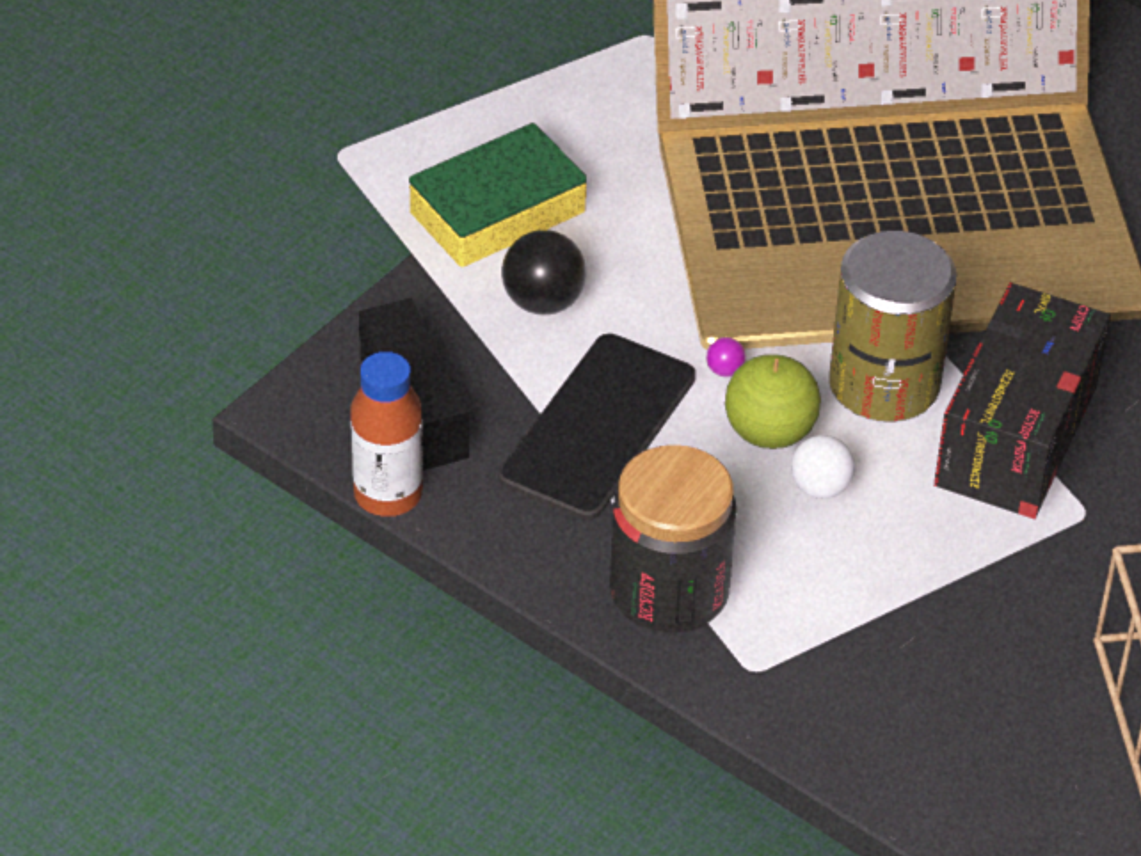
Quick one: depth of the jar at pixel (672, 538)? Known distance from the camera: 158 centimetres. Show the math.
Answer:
Distance from the camera ≈ 158.0 cm (given)
So the depth is 158.0 cm.
